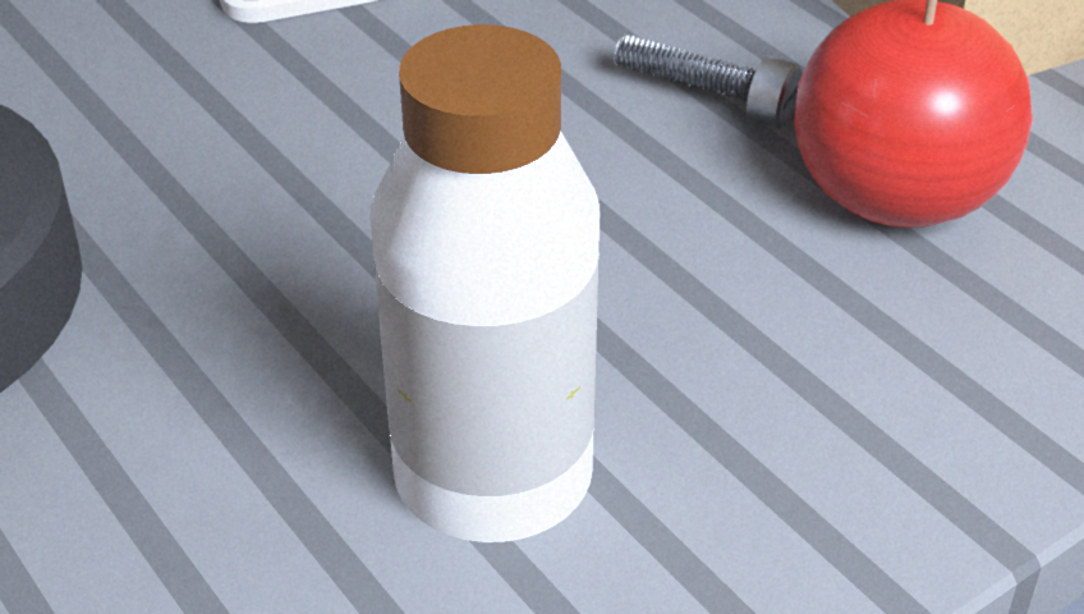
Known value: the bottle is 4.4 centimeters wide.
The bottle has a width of 4.4 centimeters.
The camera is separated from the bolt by 47.4 centimeters.
